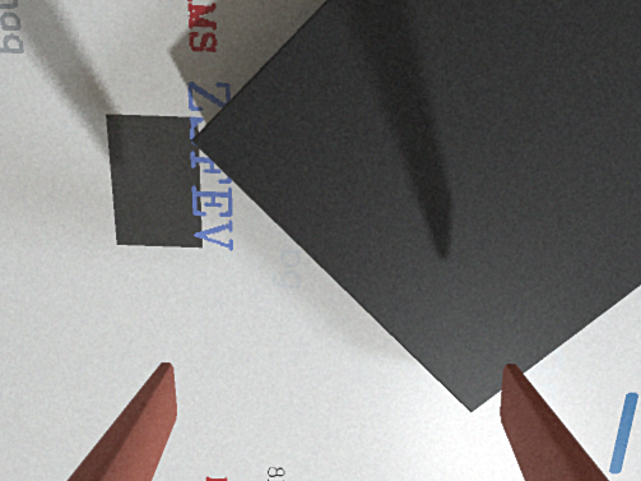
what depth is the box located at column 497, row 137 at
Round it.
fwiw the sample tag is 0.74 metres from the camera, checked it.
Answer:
0.16 metres
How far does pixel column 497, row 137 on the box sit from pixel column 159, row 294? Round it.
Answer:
0.12 metres
